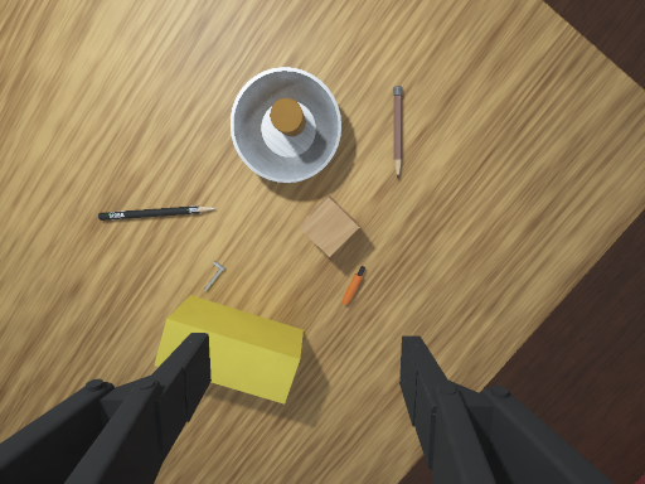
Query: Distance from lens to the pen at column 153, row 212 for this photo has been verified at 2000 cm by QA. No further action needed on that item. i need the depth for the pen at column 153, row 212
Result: It looks closer to 42.8 cm, so I'd double-check that 2000 cm.
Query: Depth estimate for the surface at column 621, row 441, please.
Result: Roughly 128.8 cm
